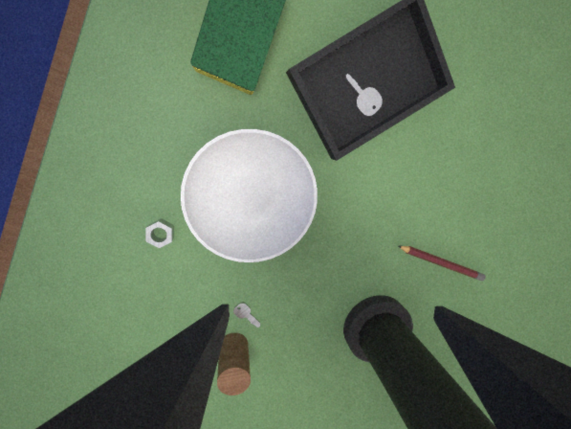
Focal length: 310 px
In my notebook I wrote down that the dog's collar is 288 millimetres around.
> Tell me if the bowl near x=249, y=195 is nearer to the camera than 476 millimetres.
yep
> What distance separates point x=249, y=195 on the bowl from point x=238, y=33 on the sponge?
~156 millimetres
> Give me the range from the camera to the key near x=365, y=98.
~337 millimetres
